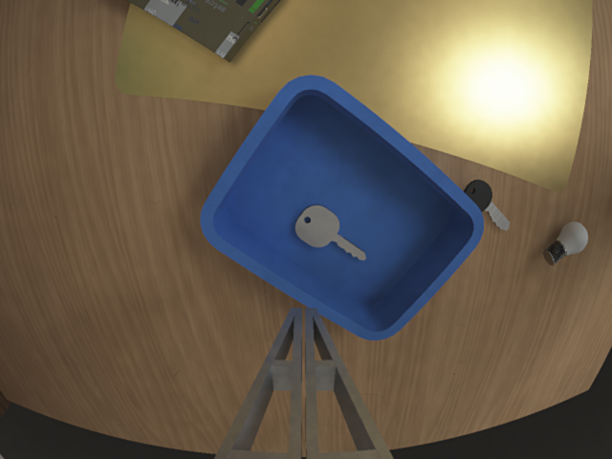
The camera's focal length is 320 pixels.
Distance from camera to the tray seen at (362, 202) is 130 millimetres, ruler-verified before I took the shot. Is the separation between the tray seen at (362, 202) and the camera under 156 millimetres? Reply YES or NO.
YES
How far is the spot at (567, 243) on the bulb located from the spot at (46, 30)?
294 millimetres
